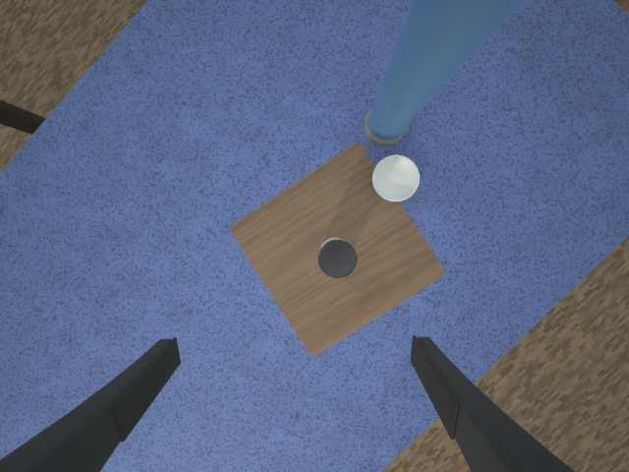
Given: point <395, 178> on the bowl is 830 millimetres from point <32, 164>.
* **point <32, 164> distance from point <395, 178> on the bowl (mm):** 830
